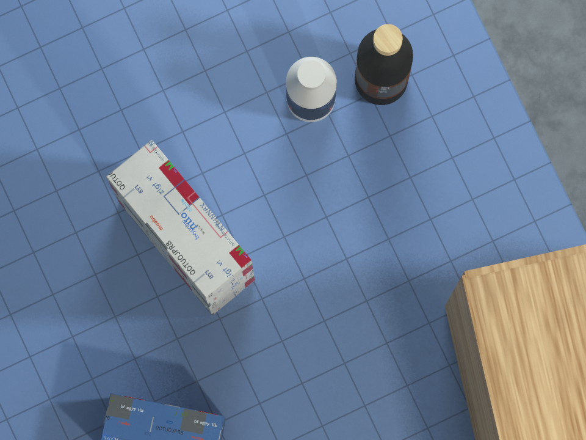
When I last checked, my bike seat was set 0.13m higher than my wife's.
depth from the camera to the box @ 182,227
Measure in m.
2.74m.
